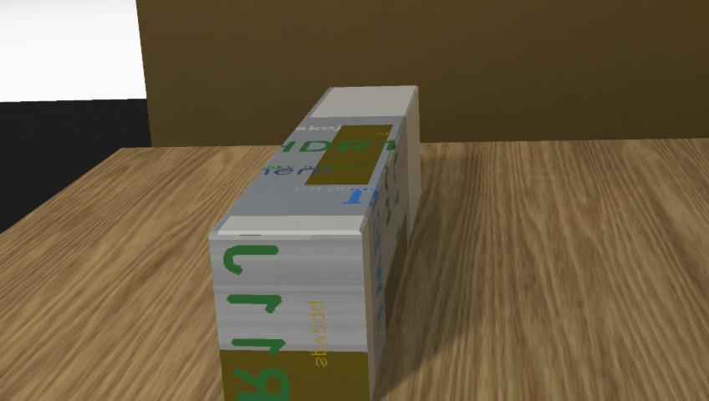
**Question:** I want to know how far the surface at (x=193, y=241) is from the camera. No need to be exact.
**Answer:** 38 centimetres

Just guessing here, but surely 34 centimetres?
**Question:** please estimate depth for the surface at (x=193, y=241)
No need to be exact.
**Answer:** 38 centimetres

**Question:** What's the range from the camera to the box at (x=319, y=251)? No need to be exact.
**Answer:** 24 centimetres

